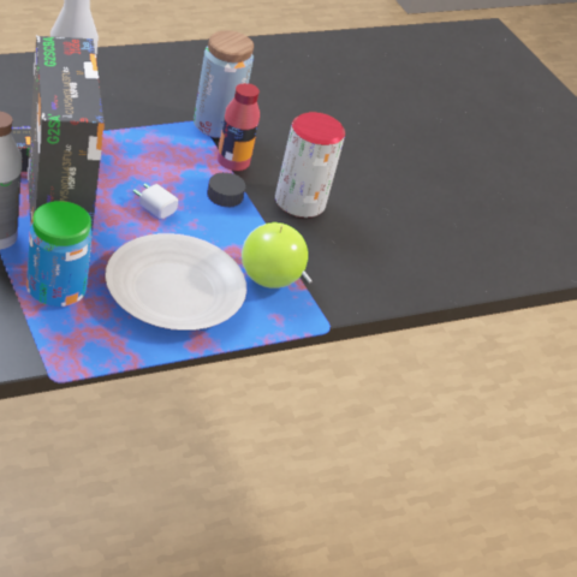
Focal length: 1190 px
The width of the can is 6 cm.
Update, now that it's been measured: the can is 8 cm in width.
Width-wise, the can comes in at 8 cm.
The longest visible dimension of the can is 16 cm.
